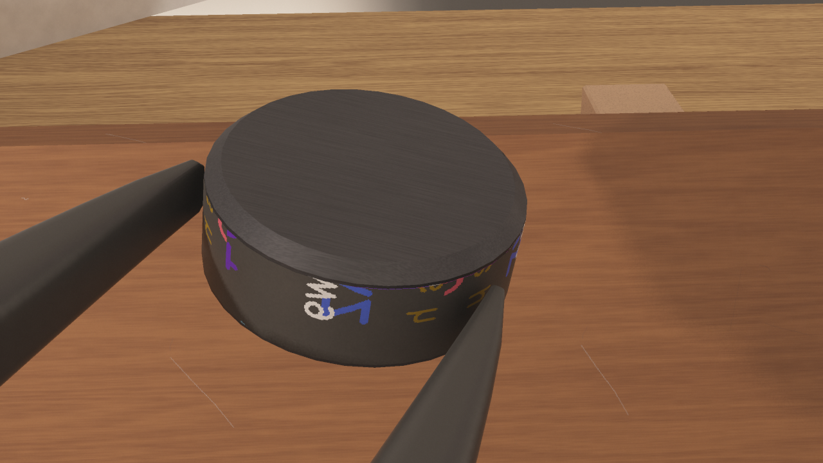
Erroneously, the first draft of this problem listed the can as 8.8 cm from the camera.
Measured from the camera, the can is 27 cm away.
